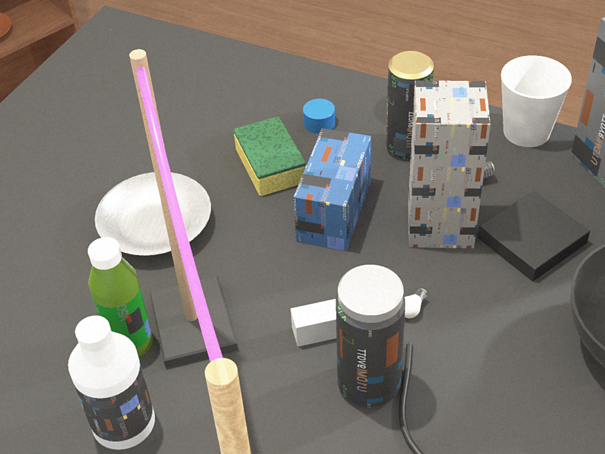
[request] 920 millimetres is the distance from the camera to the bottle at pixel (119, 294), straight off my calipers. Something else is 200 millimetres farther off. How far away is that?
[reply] 1120 millimetres
